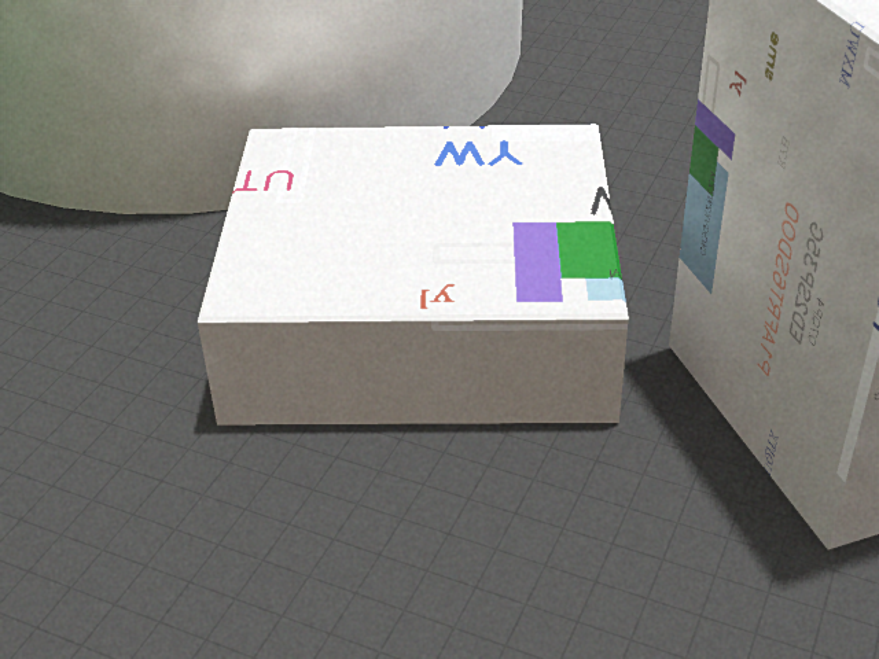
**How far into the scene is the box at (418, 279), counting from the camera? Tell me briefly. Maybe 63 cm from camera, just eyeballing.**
Somewhere near 25 cm.

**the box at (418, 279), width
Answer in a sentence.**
My estimate is 8.3 cm.

